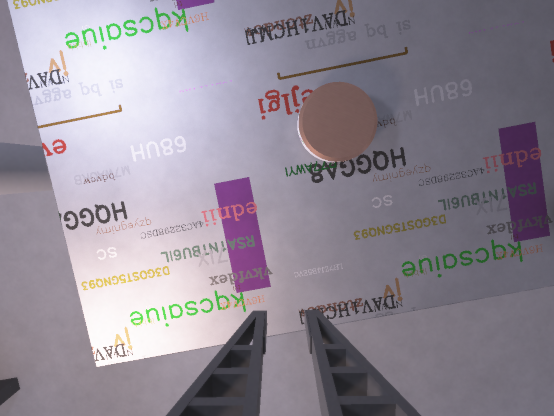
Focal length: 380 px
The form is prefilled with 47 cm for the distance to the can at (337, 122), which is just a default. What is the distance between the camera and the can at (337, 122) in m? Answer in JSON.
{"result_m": 0.407}
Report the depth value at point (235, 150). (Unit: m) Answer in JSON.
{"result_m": 0.446}
